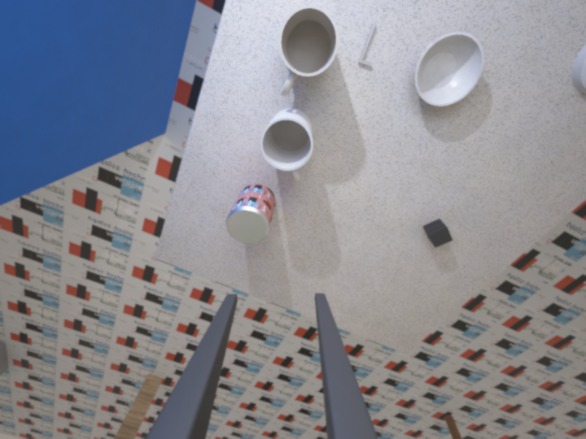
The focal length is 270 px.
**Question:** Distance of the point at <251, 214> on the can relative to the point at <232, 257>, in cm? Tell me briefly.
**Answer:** About 22.1 cm.

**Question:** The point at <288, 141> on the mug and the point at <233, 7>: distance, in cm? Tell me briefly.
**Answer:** Straight line: 20.9 cm.

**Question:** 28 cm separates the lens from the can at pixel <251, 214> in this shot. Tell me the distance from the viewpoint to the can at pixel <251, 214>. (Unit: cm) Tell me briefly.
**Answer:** Depth: 28 cm.

